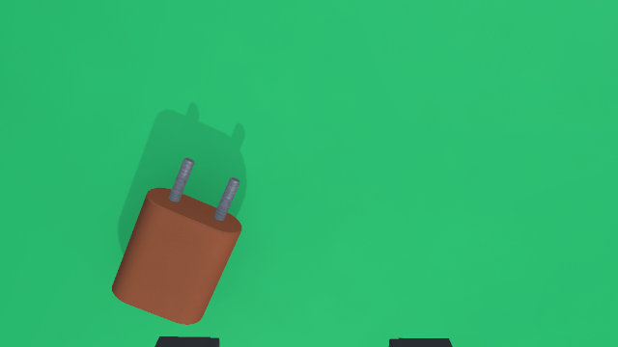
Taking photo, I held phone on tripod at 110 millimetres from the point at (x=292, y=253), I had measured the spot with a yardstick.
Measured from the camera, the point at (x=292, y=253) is 110 millimetres away.
